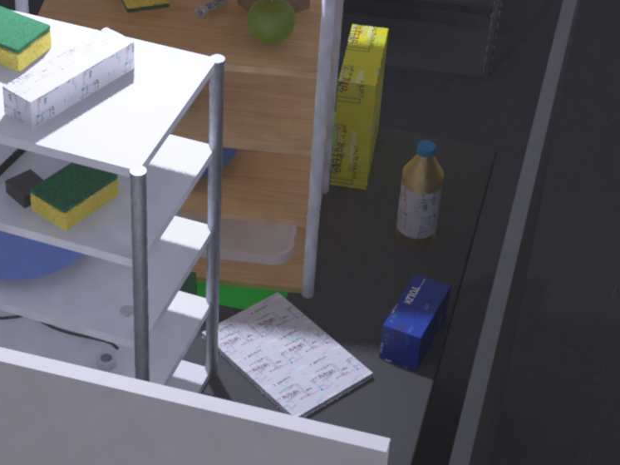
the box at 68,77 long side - 0.6 feet
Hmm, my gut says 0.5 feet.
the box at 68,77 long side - 0.6 feet
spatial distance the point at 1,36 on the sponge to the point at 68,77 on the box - 0.4 feet
